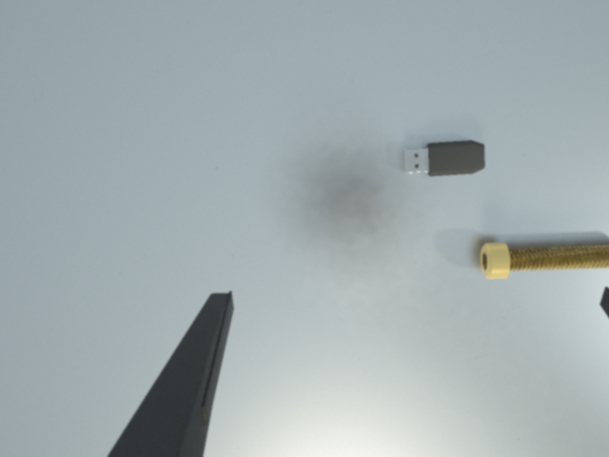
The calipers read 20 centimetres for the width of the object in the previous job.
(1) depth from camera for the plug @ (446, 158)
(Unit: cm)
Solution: 27.2
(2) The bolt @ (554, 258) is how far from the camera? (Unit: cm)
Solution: 27.1
